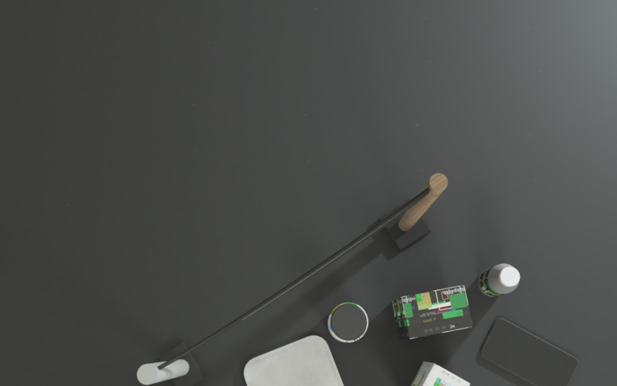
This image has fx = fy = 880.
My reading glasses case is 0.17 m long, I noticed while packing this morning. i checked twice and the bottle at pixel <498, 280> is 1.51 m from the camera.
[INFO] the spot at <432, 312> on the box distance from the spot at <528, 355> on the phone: 0.27 m
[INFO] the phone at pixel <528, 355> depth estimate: 1.61 m
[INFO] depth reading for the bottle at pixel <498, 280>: 1.51 m
